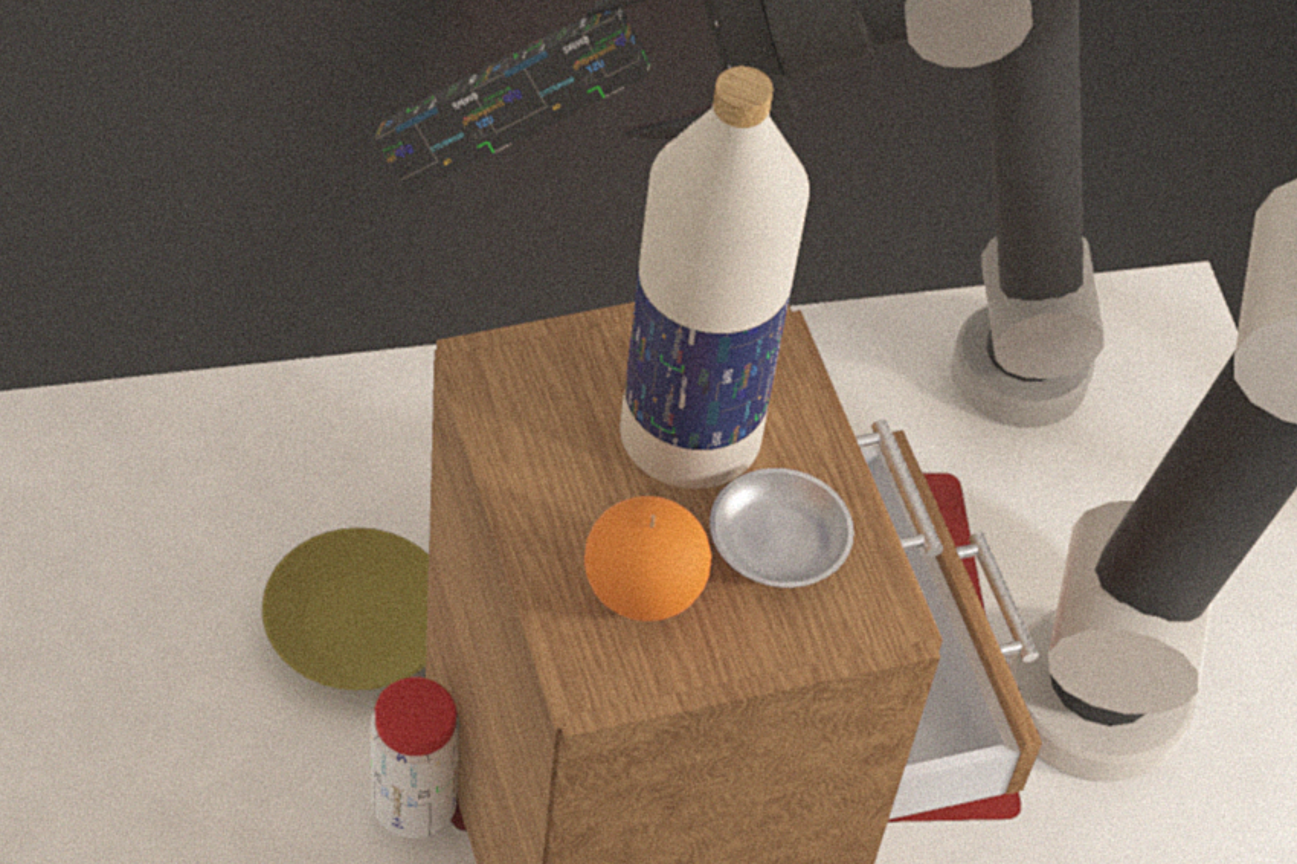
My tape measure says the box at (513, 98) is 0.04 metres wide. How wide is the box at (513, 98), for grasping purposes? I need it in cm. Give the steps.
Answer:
True size = 4.0 cm (your figure)
So the width is 4.0 cm.
